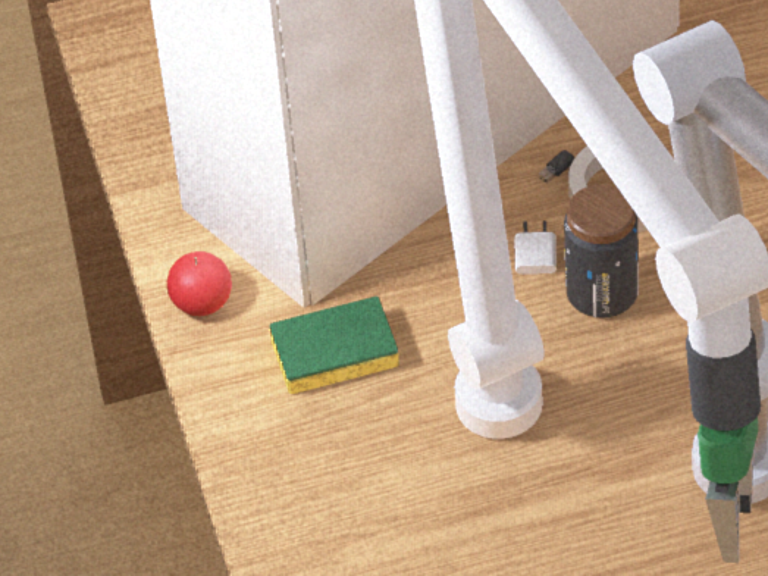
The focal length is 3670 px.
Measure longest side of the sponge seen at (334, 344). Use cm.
11 centimetres
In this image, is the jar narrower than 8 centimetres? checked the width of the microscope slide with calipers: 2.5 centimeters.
Yes
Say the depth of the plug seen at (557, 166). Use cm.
364 centimetres
